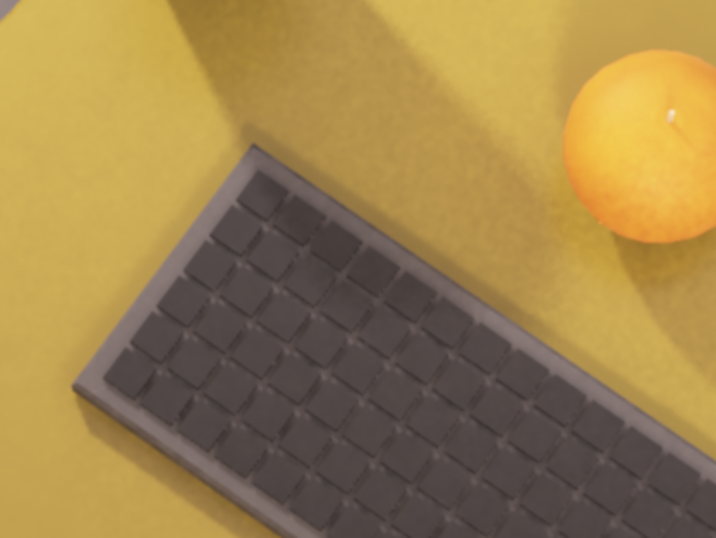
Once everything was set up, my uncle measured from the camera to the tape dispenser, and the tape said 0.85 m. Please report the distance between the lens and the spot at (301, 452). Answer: 1.64 m.
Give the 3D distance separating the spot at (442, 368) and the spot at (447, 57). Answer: 0.14 m.
